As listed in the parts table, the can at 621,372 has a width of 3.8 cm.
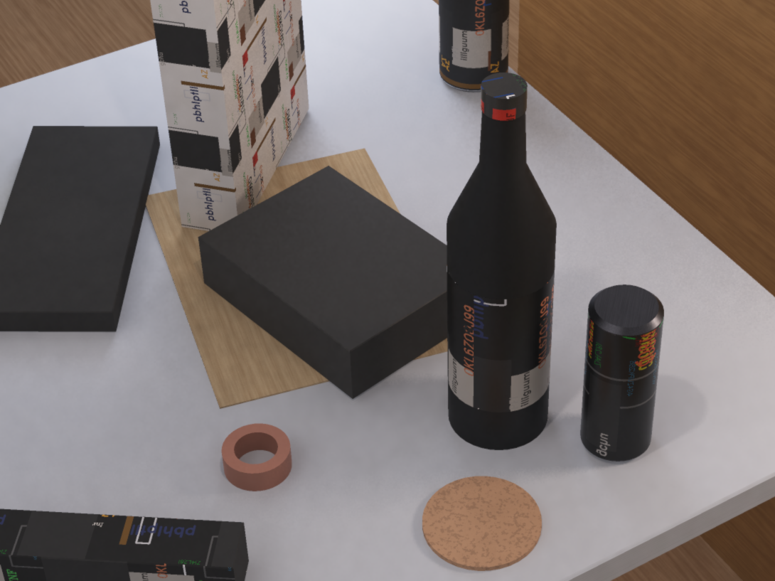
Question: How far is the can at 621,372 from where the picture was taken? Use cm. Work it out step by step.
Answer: Real size ≈ 3.8 cm (from the question)
Opposite edges: (584, 370), (657, 375)
Size in the image = sqrt((657 - 584)^2 + (375 - 370)^2) = 73 px
Focal length ≈ 1710 px
Depth = focal length * real size / size in the image = 1710 * 3.8 / 73 = 89.0 cm
